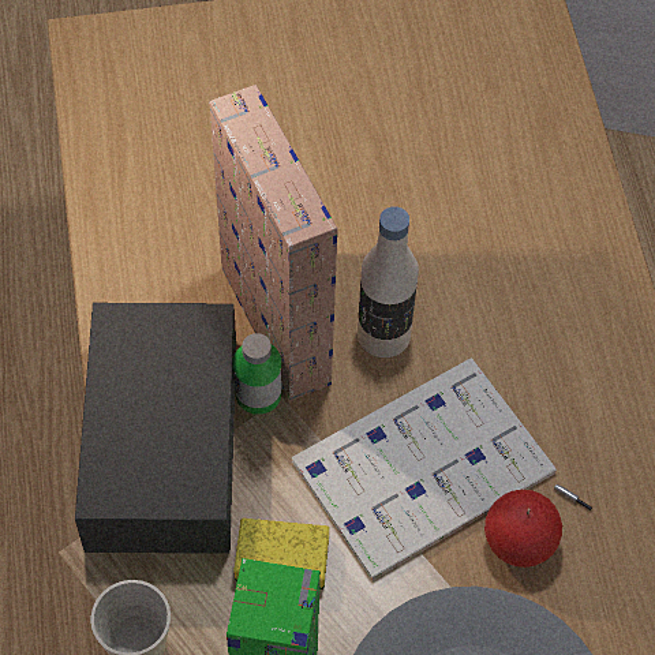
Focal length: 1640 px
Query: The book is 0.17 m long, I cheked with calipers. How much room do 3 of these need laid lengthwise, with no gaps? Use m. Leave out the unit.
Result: 0.51
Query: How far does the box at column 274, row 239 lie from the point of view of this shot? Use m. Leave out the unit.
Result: 1.15
